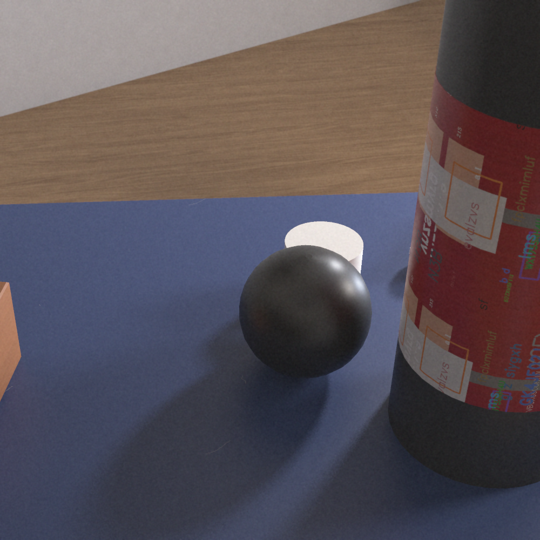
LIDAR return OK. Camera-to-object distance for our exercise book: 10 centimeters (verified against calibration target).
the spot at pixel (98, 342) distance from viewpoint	41.4 centimeters
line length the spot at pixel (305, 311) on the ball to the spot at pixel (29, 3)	359.6 centimeters
